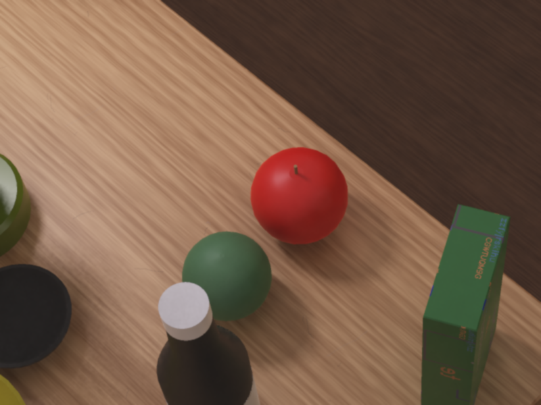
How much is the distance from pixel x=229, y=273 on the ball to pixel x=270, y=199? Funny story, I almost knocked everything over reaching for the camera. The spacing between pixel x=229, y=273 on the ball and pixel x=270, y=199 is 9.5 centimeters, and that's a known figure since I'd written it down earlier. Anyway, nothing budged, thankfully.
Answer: 9.5 centimeters
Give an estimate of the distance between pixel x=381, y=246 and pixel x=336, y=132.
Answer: 109.8 centimeters
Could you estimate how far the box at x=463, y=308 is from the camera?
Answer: 124.6 centimeters
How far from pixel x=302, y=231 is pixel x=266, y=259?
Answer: 5 centimeters
